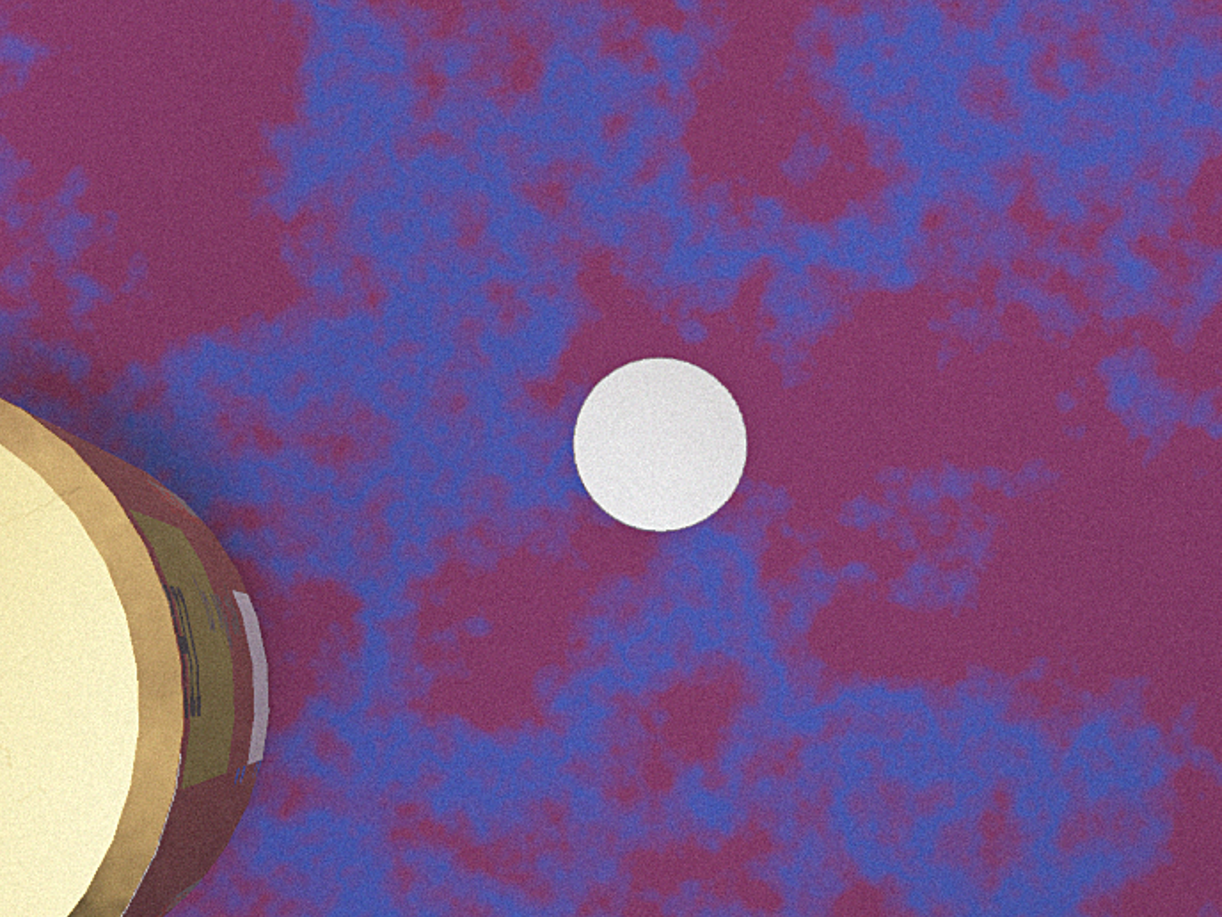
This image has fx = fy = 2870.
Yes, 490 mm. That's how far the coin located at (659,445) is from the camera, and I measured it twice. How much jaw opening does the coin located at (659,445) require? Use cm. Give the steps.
Depth ≈ 49.0 cm (your figure)
Endpoints: (598, 383), (720, 505)
Size in pixels = √((720 - 598)² + (505 - 383)²) = 173 px
Real size = depth · size in pixels / focal length = 49.0 · 173 / 2870 = 3.0 cm
